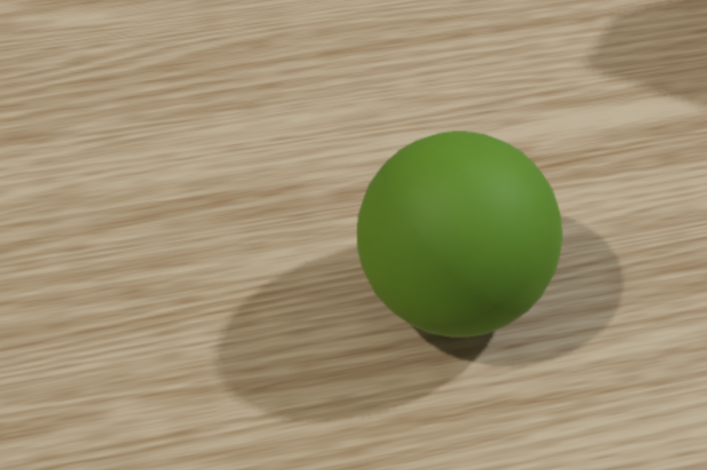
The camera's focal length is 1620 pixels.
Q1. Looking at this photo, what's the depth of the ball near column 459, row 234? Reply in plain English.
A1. That's 418 millimeters.

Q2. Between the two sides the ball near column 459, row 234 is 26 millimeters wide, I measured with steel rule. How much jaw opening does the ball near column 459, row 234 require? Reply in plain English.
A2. That's given as 26 millimeters.

